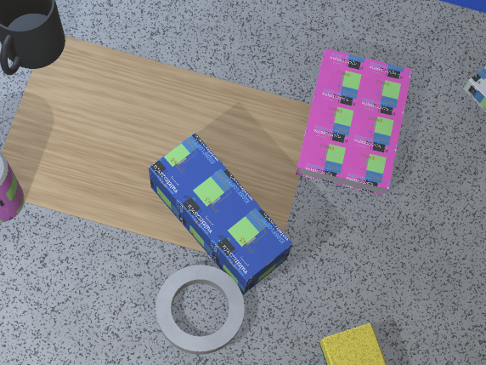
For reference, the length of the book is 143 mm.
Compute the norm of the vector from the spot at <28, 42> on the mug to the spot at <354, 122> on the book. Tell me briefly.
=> Straight line: 344 mm.
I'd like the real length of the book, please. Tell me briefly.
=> According to the information above, 143 mm.
